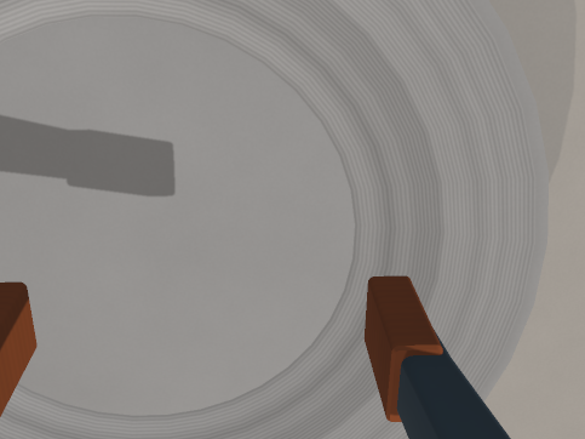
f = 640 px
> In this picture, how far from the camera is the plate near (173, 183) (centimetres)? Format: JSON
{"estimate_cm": 16.5}
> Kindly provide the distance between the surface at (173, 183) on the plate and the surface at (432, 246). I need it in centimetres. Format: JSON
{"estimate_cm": 7}
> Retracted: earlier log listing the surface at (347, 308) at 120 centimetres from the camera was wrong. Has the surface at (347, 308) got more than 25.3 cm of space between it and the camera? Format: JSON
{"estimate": false}
